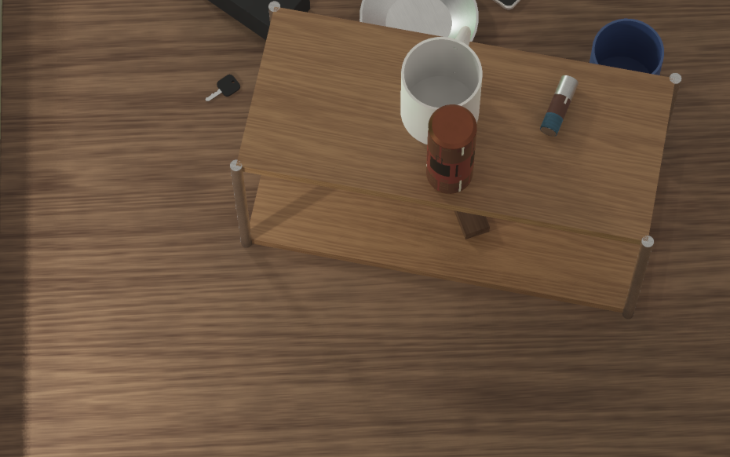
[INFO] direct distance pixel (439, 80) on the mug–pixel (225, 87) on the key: 0.37 m
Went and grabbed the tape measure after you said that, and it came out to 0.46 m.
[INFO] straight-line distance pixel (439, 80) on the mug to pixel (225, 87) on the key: 0.46 m
